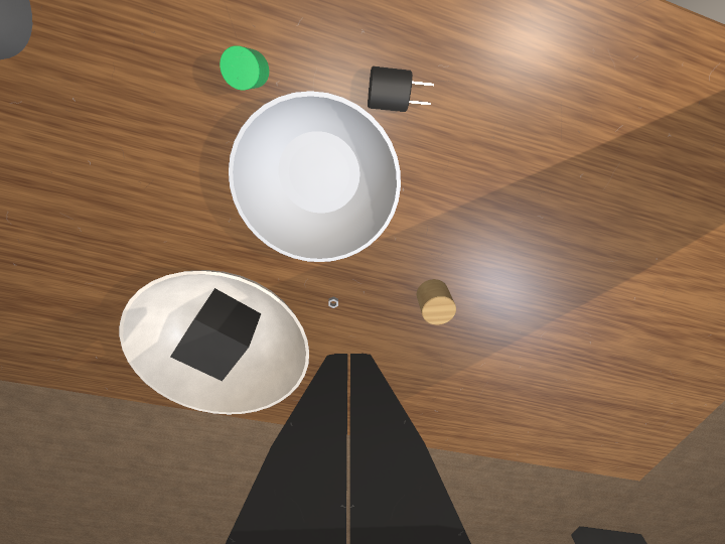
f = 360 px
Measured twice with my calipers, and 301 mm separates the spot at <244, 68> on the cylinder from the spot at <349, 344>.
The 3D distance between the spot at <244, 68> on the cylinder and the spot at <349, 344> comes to 301 mm.
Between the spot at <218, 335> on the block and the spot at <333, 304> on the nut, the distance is 124 mm.
